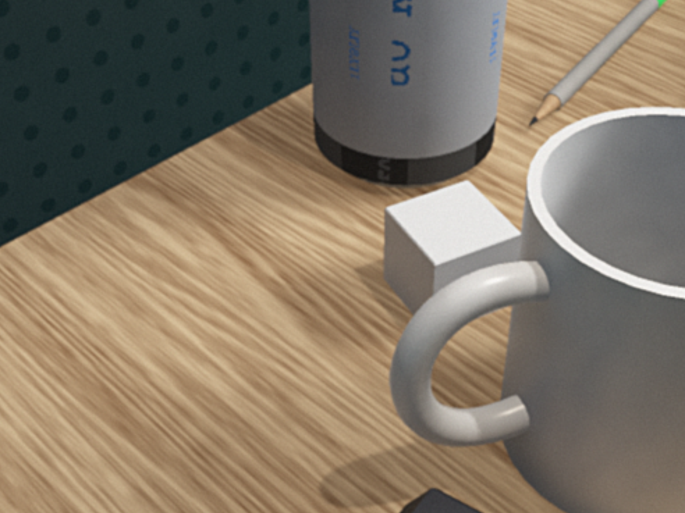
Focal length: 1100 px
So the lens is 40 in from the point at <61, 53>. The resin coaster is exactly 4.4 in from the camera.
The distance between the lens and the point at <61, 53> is 40 in.
